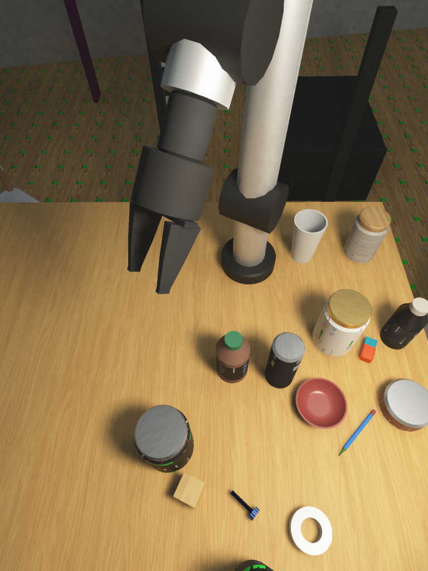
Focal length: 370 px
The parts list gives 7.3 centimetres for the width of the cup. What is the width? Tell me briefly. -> The cup has a width of 7.3 centimetres.
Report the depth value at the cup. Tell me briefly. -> The z-distance from the camera to the cup is 93.8 centimetres.
